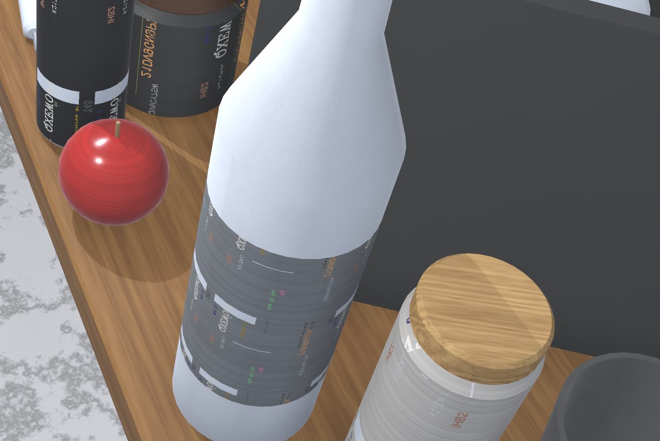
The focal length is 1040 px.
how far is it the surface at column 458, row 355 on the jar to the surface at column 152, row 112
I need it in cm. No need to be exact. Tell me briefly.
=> 32 centimeters or so.
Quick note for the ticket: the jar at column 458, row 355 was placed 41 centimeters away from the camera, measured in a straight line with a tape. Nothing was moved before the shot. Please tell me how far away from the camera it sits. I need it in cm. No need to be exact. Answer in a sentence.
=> That's 41 centimeters.
